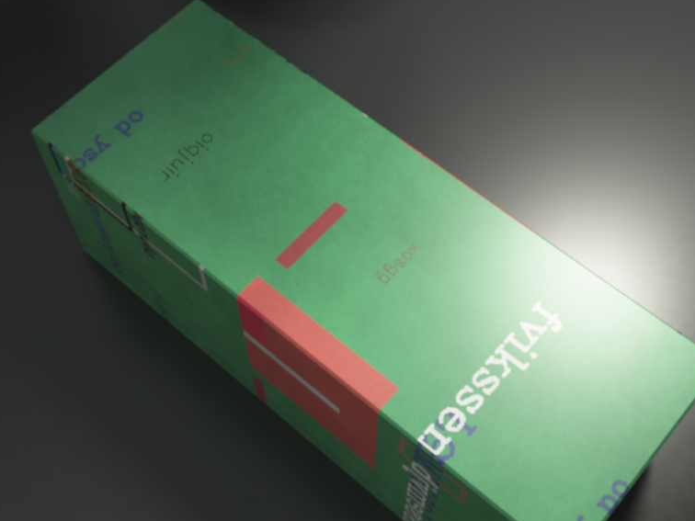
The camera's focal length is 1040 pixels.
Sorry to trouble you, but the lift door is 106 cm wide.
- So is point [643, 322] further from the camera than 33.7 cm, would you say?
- no
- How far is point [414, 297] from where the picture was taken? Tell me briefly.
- It's 28.1 cm away.
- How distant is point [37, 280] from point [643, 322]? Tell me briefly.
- ~20.8 cm
